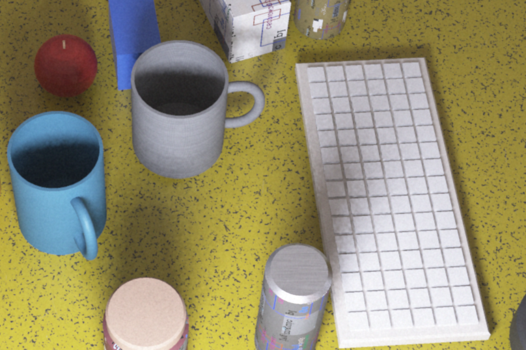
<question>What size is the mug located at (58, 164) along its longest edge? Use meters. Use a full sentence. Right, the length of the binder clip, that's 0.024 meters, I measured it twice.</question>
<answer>The longest visible dimension of the mug located at (58, 164) is 0.133 meters.</answer>
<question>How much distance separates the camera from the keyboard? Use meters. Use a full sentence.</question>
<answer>Seen from the camera, the keyboard lies at a depth of 1.163 meters.</answer>
